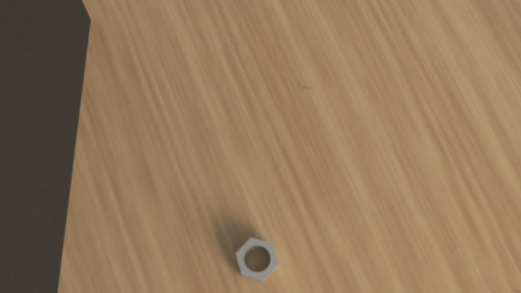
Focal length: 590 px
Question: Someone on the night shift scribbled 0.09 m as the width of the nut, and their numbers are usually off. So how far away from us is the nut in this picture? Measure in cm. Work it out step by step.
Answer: Physical size ≈ 1.5 cm
Endpoints: (241, 276), (272, 243)
Size in the image = √((272 − 241)² + (276 − 243)²) = 45 px
Distance = focal length × physical size ÷ size in the image = 590 × 1.5 ÷ 45 = 19.7 cm
